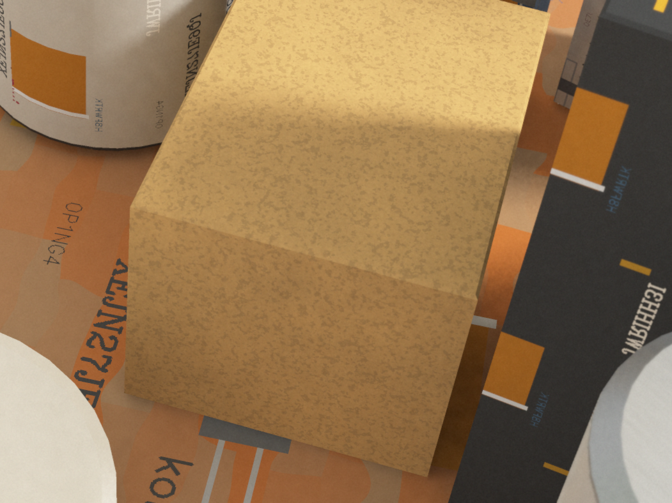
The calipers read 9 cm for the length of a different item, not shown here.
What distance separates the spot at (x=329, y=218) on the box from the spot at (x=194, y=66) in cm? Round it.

10 cm.

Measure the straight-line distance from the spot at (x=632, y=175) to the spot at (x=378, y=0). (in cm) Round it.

13 cm.

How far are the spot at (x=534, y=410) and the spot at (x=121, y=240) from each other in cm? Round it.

14 cm.

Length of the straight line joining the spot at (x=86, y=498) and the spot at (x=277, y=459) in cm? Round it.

6 cm.

